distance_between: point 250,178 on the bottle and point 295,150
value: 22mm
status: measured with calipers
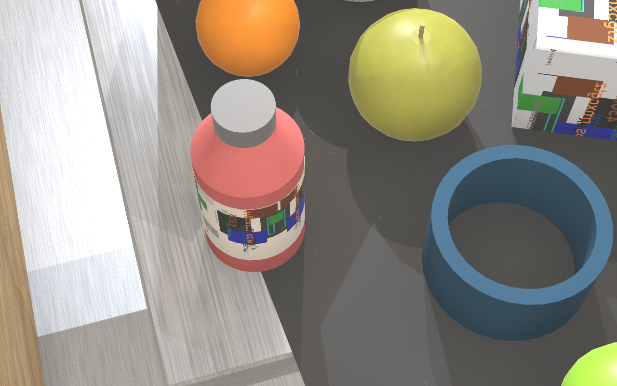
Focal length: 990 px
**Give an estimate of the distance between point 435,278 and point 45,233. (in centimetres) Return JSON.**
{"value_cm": 78.2}

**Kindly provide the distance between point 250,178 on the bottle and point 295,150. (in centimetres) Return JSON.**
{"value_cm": 2.2}

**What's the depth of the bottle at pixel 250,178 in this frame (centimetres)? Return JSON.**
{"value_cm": 37.4}

